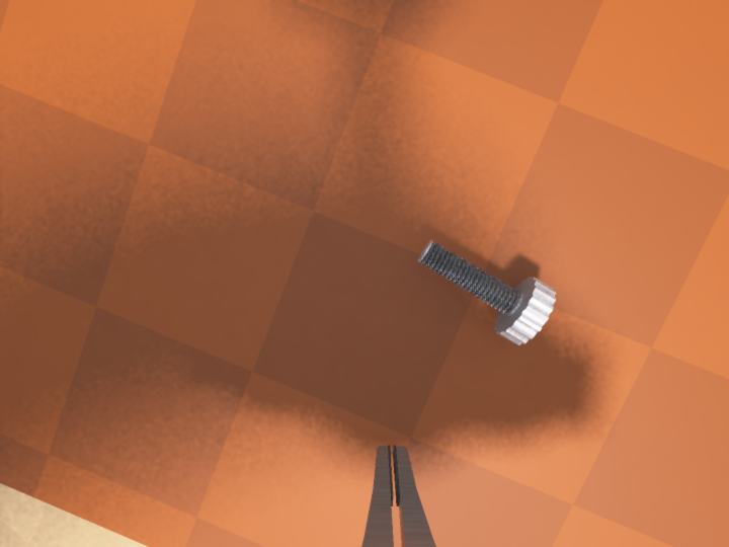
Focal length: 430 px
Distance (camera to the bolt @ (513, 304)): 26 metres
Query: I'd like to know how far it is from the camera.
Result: That 26 metres doesn't fit this picture. I'd estimate 0.123 metres.
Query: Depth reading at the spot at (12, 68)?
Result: Roughly 0.138 metres.
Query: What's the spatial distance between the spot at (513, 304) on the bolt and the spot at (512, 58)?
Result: Roughly 0.072 metres.
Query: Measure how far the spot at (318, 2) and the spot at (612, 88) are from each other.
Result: Roughly 0.09 metres.
